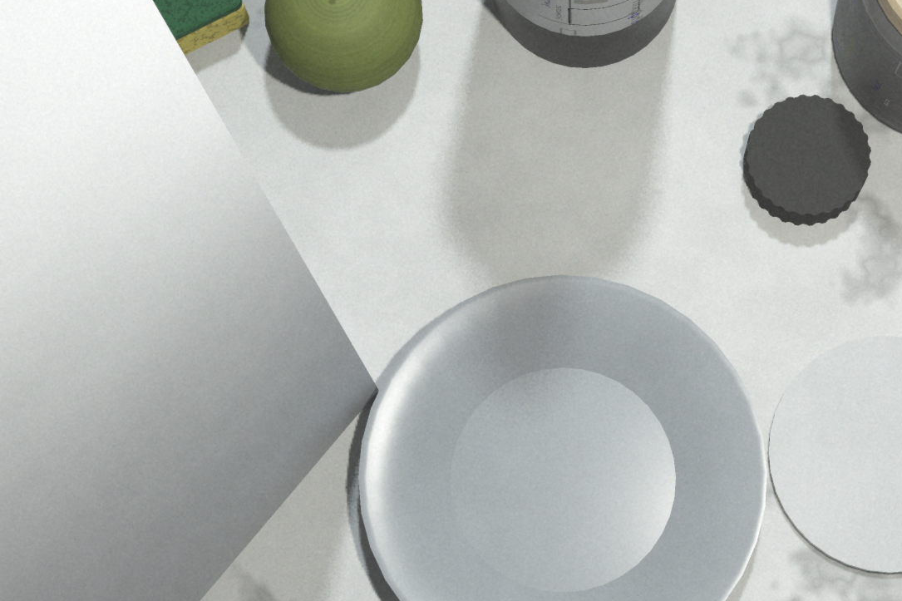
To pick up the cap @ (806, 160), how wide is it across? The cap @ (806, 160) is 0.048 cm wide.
That 0.048 cm doesn't fit this picture. I'd estimate 0.048 metres.
